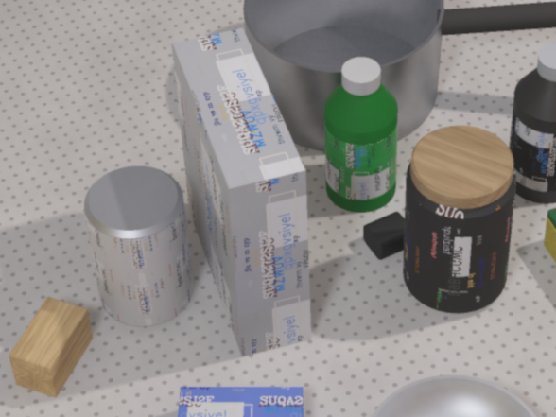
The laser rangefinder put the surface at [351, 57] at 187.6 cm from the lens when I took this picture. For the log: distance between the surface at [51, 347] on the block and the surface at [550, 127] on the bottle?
about 53.9 cm

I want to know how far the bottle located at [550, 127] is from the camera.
about 163.4 cm

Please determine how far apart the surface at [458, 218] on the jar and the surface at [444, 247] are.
about 4.3 cm

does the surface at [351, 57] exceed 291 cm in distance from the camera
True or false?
false

